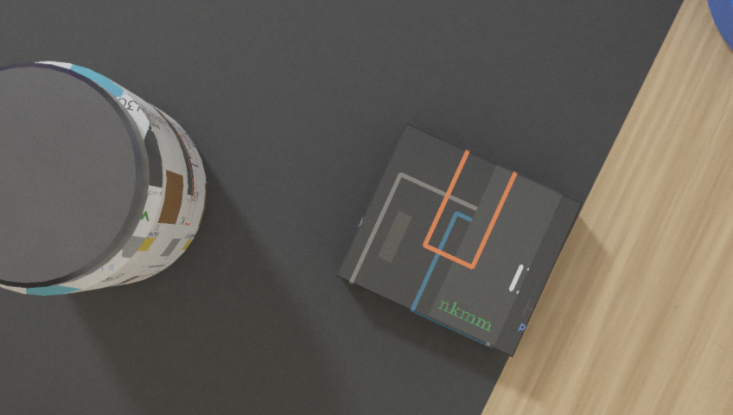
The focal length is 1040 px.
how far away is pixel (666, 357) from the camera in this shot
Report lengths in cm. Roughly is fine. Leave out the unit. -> 49
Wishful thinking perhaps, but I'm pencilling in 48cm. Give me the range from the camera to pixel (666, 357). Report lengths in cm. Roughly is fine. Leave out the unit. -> 49
